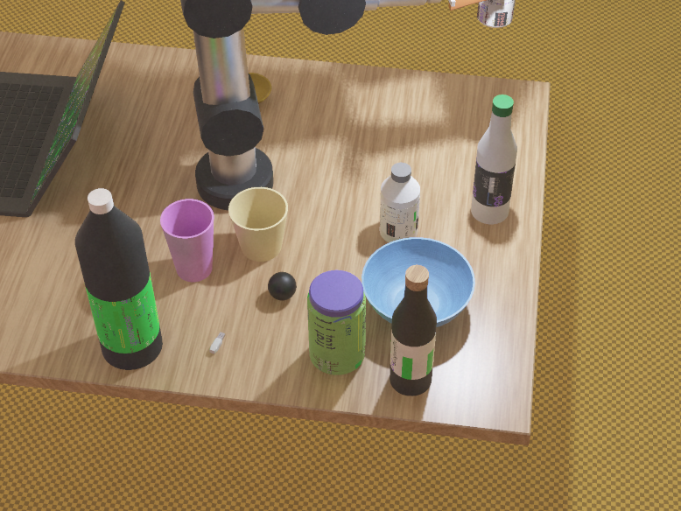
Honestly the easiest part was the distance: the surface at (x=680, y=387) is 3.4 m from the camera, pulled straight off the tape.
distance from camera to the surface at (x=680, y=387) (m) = 3.4
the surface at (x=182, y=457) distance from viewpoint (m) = 3.3
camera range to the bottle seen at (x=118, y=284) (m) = 2.1
